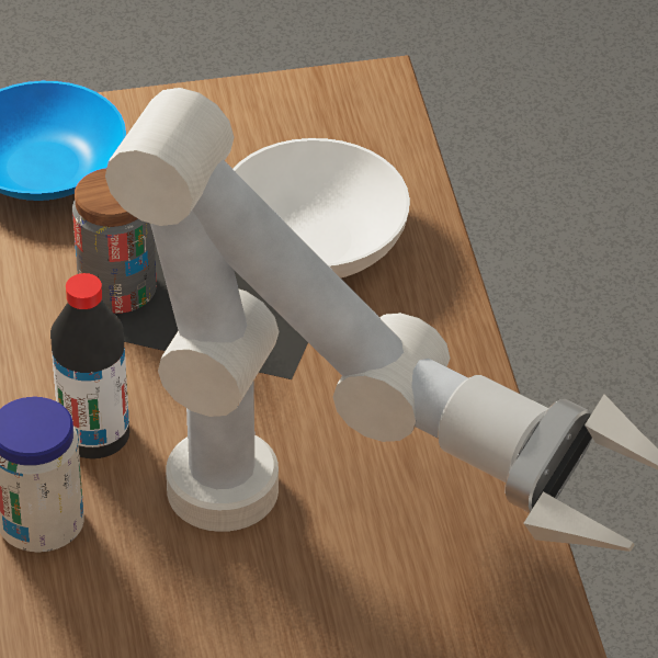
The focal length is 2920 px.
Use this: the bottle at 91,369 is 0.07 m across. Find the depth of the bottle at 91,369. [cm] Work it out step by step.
Actual size ≈ 7.0 cm (given)
Endpoints: (52, 368), (125, 363)
Apparent size = √((125 - 52)² + (368 - 363)²) = 73 px
Depth = focal length × actual size / apparent size = 2920 × 7.0 / 73 = 280.0 cm
